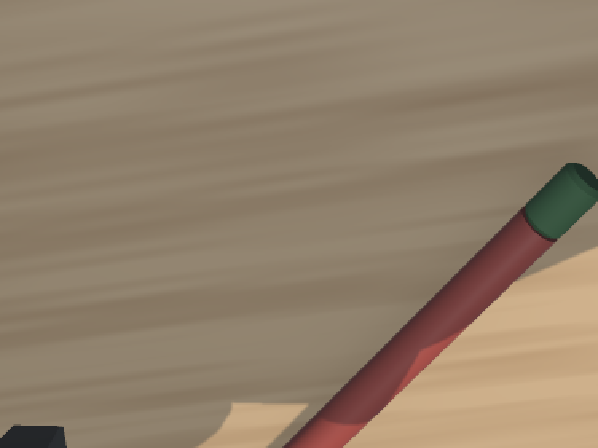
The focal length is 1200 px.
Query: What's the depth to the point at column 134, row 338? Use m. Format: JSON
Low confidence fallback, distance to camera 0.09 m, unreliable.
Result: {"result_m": 0.23}
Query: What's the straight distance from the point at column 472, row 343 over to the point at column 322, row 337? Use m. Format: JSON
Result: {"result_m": 0.03}
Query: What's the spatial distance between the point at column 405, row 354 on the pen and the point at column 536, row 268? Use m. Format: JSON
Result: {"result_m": 0.03}
